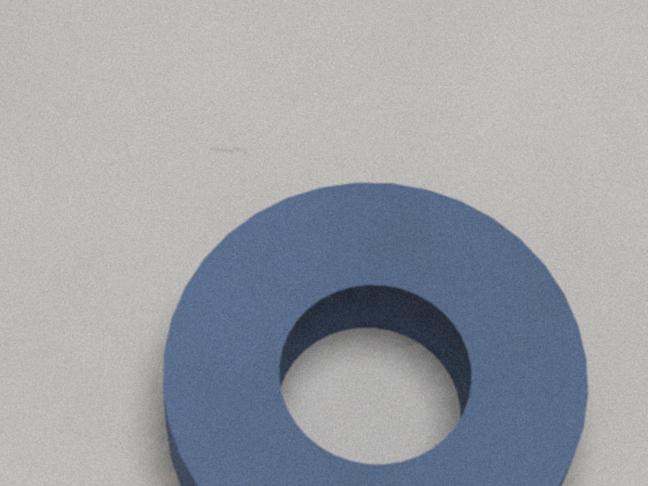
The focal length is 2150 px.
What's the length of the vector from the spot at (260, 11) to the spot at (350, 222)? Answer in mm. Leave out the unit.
58

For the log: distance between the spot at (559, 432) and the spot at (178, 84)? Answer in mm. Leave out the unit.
101

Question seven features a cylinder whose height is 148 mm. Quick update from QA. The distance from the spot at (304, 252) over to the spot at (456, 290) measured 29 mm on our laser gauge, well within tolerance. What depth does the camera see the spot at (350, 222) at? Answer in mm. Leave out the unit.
404

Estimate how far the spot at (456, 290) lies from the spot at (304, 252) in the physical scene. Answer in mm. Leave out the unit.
29

